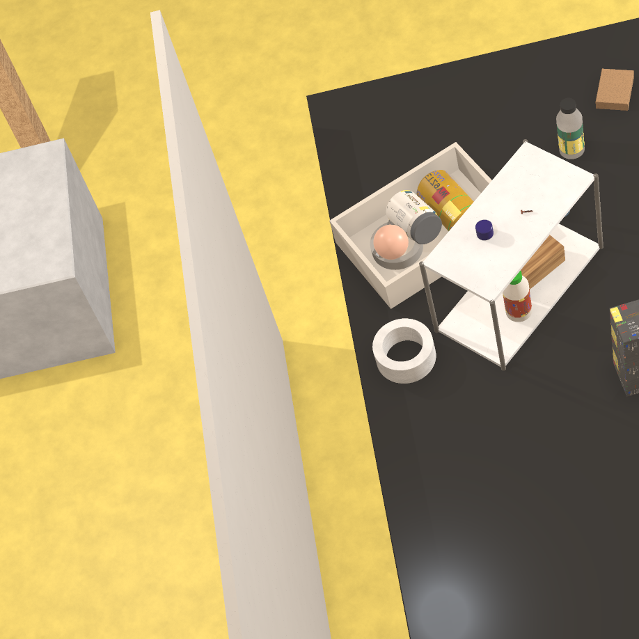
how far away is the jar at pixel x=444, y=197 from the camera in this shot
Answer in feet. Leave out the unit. 11
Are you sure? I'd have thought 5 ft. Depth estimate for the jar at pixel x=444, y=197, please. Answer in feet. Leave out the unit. 11
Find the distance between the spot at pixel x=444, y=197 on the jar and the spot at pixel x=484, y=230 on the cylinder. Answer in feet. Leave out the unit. 1
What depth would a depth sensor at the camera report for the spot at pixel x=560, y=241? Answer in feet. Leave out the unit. 11
